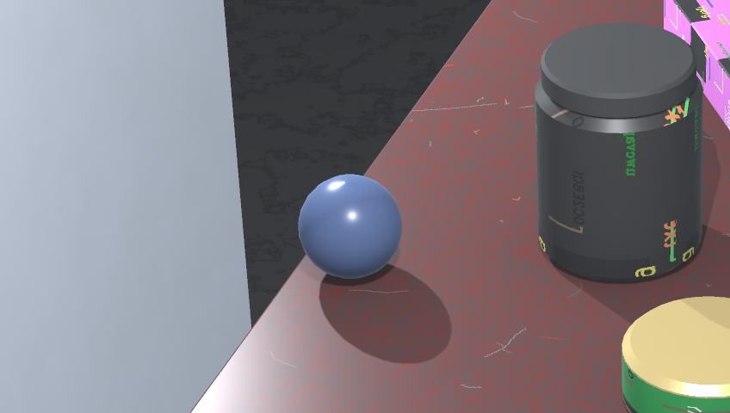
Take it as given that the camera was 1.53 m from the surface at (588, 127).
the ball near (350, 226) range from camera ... 1.56 m
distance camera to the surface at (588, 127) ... 1.53 m
